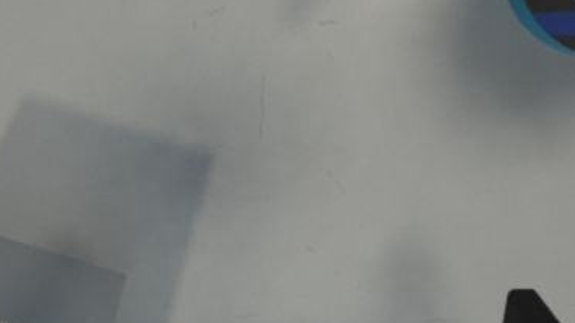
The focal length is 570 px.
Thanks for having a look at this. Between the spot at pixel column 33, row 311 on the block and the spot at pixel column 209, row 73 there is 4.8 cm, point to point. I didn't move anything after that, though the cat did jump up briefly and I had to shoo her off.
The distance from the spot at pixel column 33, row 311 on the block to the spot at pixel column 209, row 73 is 4.8 cm.
